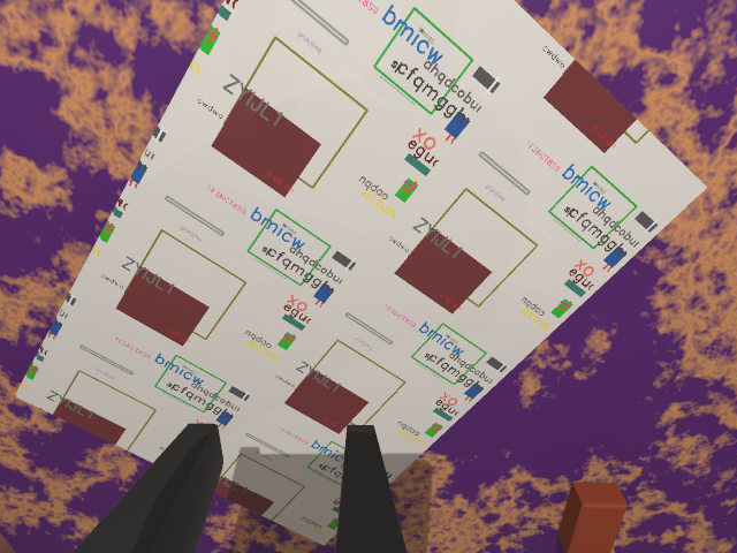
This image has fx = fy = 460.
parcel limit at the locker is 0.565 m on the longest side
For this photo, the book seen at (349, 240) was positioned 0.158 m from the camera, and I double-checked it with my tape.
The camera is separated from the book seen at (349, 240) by 0.158 m.
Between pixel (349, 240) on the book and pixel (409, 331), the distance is 0.042 m.
